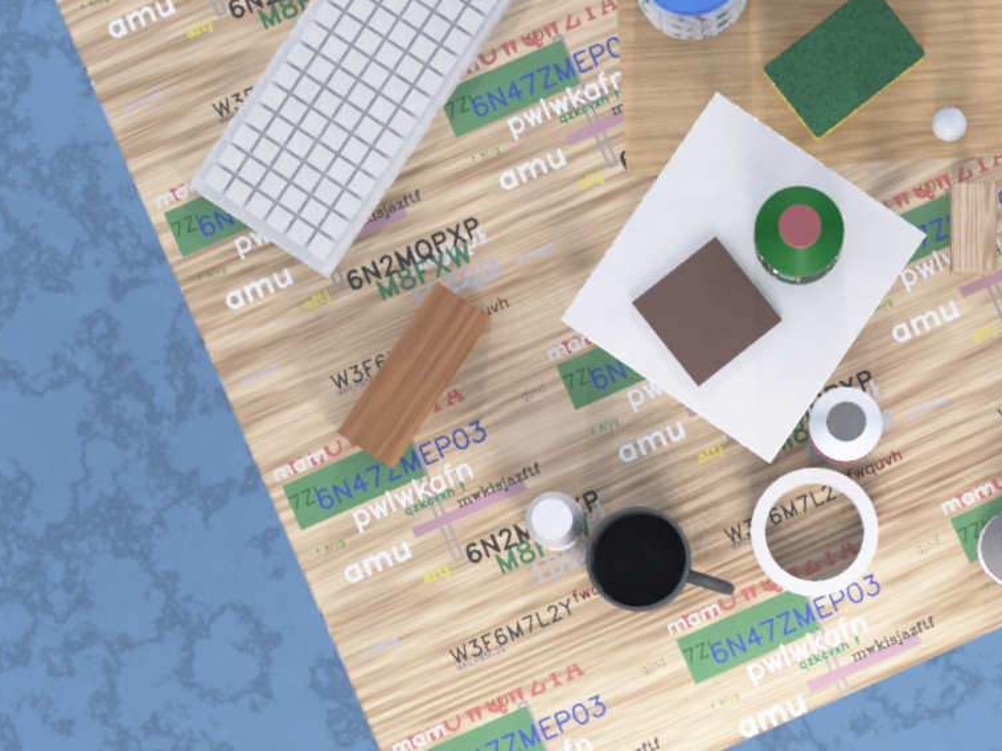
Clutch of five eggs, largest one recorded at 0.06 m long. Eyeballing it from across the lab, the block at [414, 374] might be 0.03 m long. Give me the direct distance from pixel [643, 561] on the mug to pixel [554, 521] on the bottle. About 0.13 m.
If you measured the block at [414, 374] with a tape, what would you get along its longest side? About 0.14 m.
